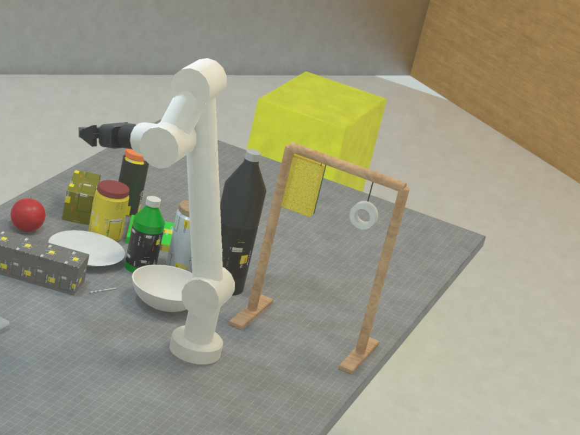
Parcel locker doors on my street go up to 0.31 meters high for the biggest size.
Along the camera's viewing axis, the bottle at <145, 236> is 3.16 meters out.
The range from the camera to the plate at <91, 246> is 3.26 meters.
